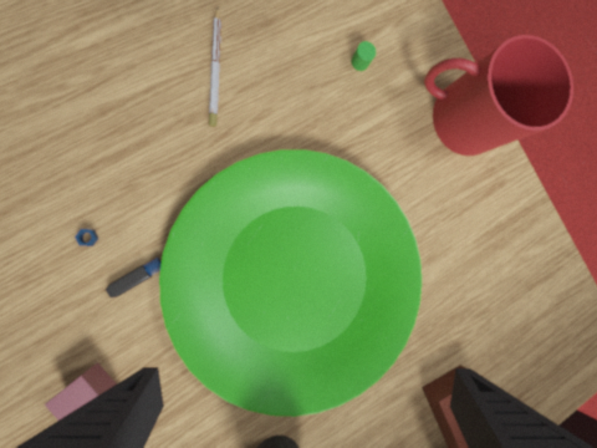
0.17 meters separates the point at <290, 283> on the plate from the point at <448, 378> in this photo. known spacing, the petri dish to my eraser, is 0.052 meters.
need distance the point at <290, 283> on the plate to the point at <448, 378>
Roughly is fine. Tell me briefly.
No need to estimate: it's 0.17 meters.
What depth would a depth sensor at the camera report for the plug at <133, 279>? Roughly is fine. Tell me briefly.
That's 0.29 meters.
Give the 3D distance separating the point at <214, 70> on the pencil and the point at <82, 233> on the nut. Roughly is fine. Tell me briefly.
It comes to 0.17 meters.
